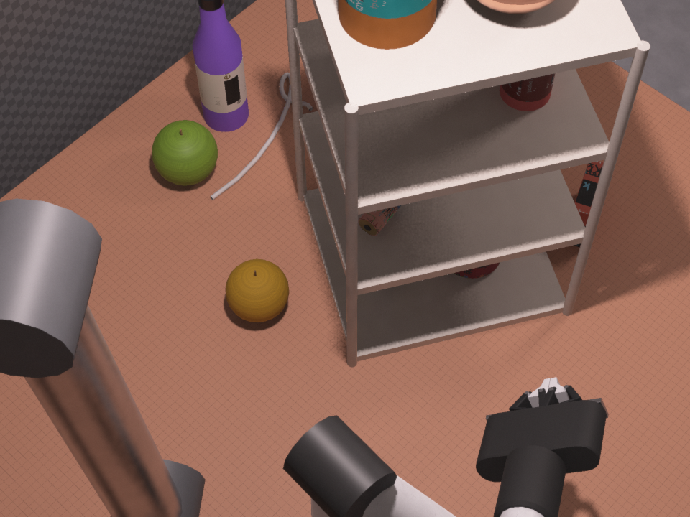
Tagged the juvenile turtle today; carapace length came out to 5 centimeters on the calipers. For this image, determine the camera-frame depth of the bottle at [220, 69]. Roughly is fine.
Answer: 158 centimeters, roughly.
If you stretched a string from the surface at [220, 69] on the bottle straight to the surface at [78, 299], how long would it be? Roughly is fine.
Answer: 79 centimeters or so.
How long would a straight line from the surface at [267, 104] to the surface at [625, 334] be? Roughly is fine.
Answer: About 56 centimeters.
